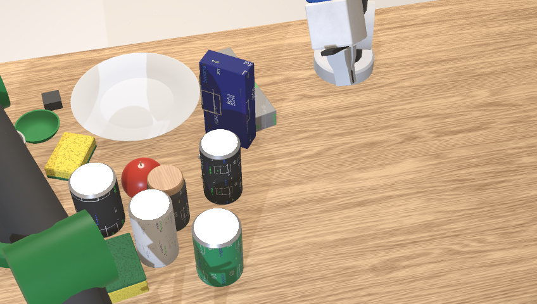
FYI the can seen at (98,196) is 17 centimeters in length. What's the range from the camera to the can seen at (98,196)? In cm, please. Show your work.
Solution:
True size ≈ 17.0 cm (as stated)
Opposite edges: (88, 163), (106, 237)
Apparent size = sqrt((106 - 88)^2 + (237 - 163)^2) = 76 px
Focal length ≈ 780 px
Depth = focal length * true size / apparent size = 780 * 17.0 / 76 = 174.5 cm
